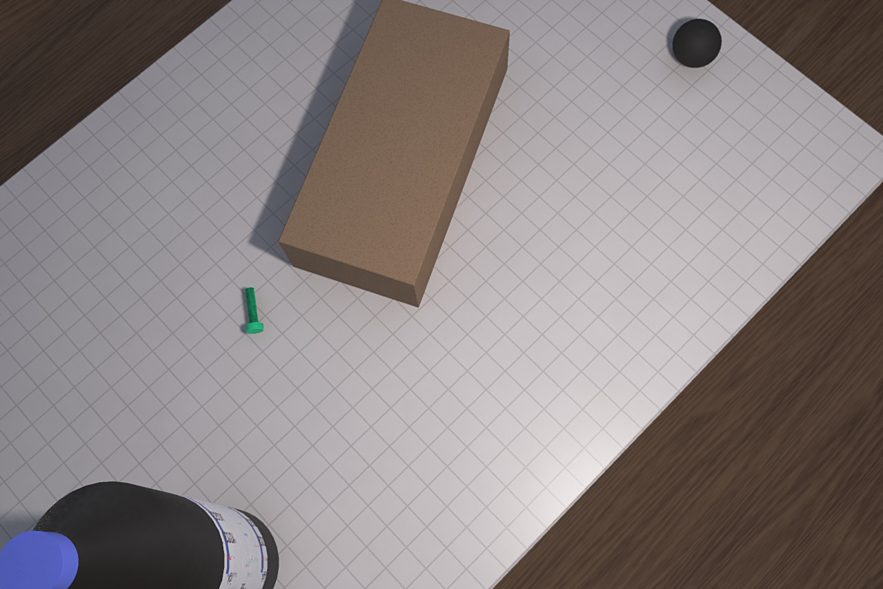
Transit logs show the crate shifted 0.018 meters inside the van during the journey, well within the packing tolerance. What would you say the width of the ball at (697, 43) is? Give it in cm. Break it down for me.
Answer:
Depth ≈ 76.7 cm
Endpoints: (672, 43), (721, 43)
Apparent size = 721 − 672 = 49 px
Focal length ≈ 860 px
True size = depth × apparent size / focal length = 76.7 × 49 / 860 = 4.4 cm
